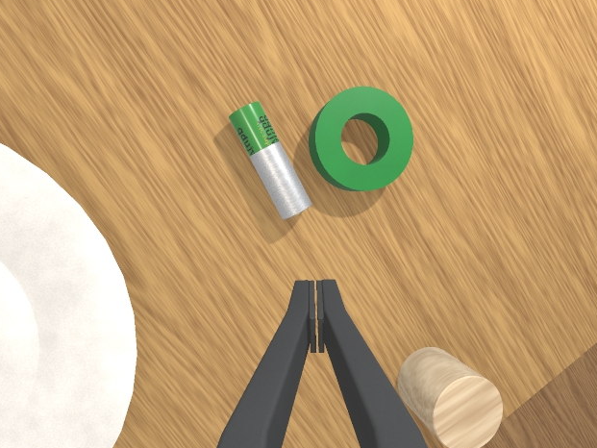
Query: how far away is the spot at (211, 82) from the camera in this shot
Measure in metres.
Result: 0.24 m
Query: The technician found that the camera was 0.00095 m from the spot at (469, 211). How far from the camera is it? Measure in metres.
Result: About 0.279 m, going by the photo. Is 0.00095 m a typo?
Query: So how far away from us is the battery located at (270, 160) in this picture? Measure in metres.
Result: 0.229 m
